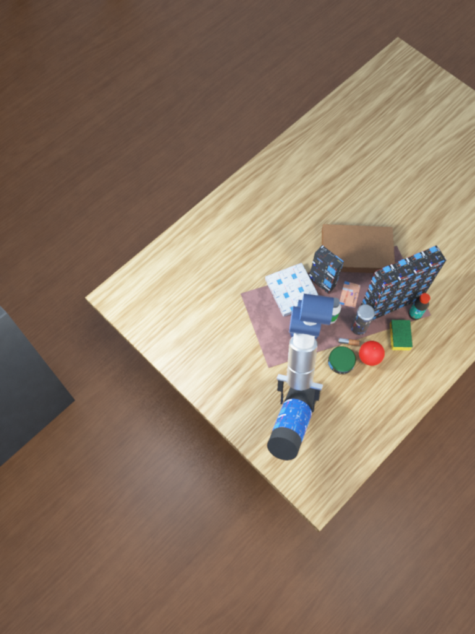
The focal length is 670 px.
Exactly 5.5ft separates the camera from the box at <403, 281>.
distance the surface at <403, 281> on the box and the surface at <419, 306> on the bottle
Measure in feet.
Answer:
0.5
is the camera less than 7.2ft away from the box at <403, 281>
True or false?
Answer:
true
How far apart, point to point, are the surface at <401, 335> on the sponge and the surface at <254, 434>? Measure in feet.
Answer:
1.6
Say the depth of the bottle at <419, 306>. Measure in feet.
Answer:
5.9
